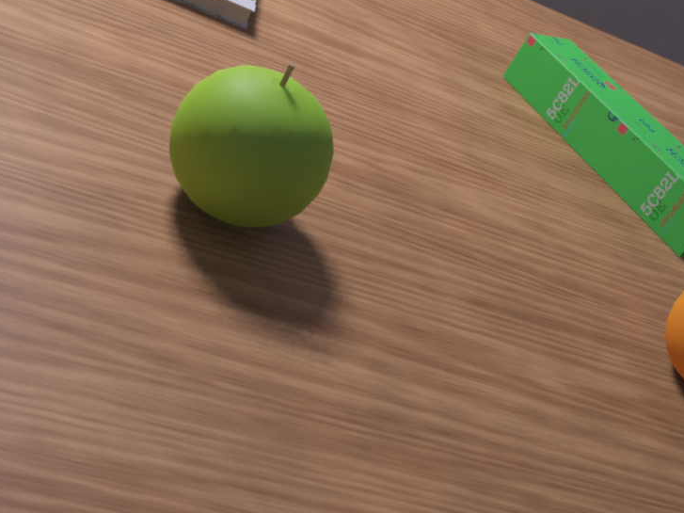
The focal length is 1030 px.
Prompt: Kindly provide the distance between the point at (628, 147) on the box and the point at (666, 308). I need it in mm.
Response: 126 mm

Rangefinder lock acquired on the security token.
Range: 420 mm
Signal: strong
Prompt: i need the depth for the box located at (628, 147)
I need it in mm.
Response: 649 mm

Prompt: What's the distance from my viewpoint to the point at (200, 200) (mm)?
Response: 419 mm

